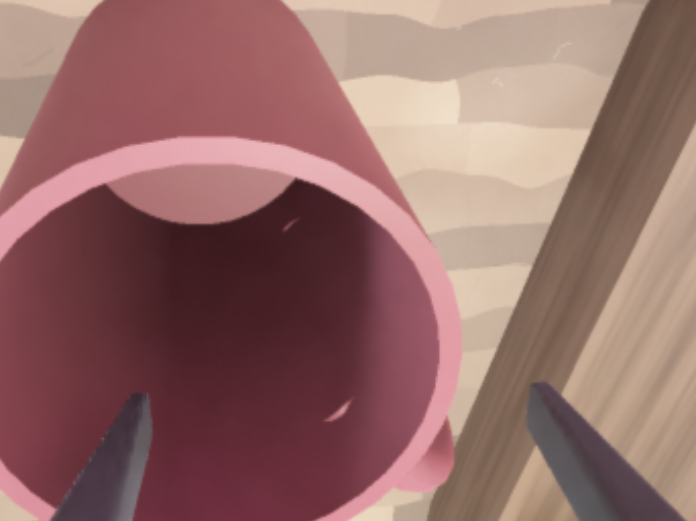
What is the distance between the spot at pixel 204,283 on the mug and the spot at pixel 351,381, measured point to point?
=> 0.061 metres
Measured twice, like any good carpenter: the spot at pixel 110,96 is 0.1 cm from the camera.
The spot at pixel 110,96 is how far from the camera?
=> It looks closer to 0.103 metres, so I'd double-check that 0.1 cm.
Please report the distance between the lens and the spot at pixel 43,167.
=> 0.089 metres
